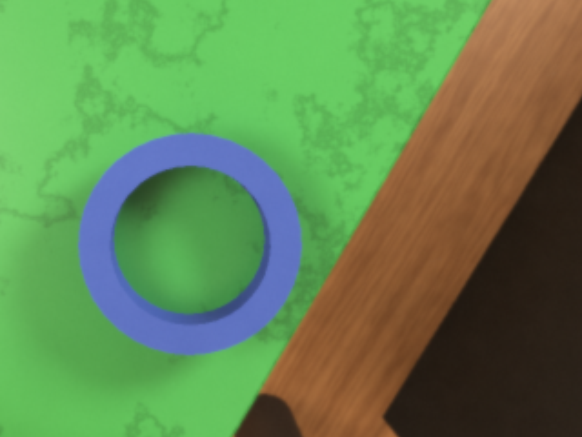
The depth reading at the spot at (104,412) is 37.5 cm.
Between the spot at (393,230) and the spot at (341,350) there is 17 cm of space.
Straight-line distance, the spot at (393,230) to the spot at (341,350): 17 cm.
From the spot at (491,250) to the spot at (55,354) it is 74.5 cm.
